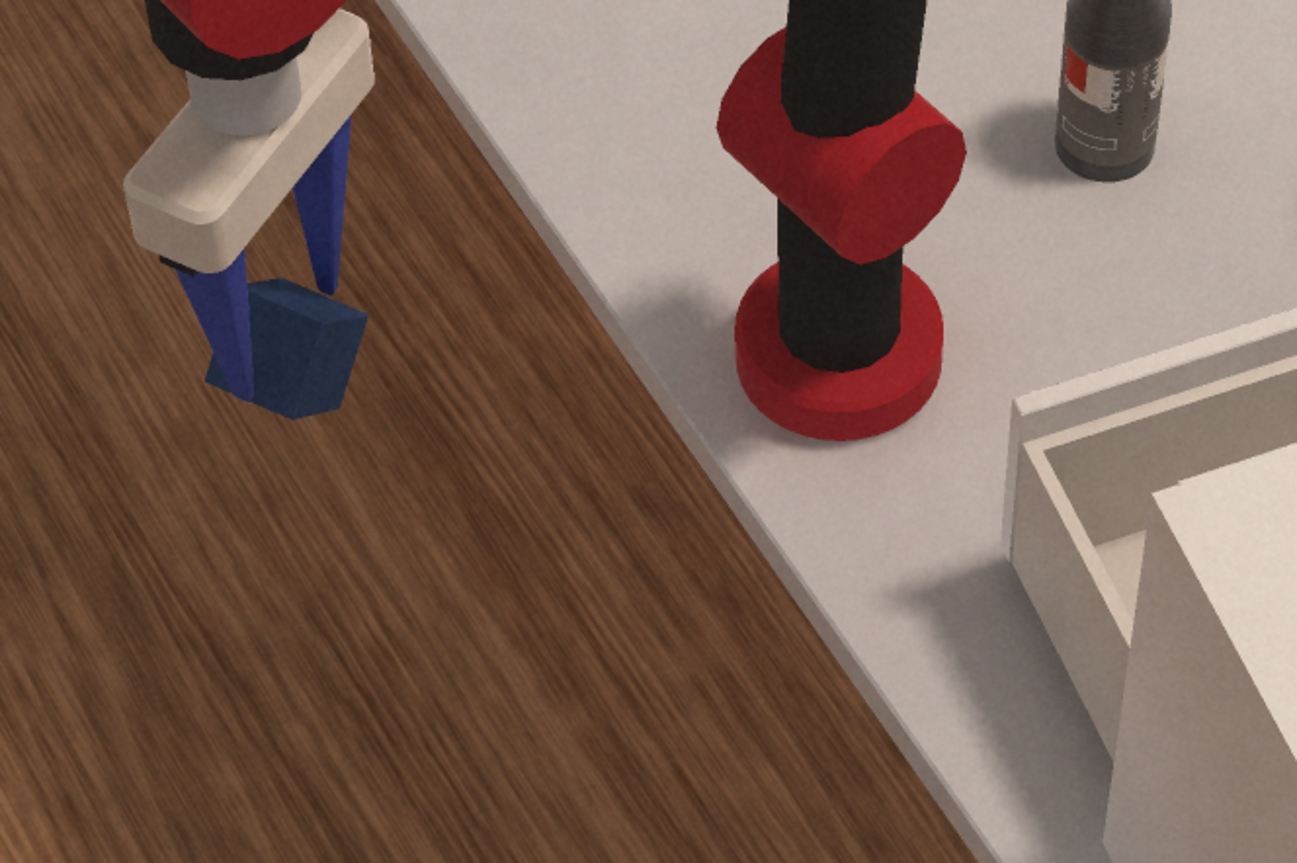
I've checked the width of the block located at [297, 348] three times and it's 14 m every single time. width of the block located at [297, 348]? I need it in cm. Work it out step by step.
14 m can't be right, so I'll go by the picture.
Distance from the camera ≈ 161.2 cm
Endpoints: (250, 337), (351, 368)
Size in the image = √((351 − 250)² + (368 − 337)²) = 106 px
Focal length ≈ 3530 px
Actual size = distance from the camera × size in the image ÷ focal length = 161.2 × 106 ÷ 3530 = 4.8 cm
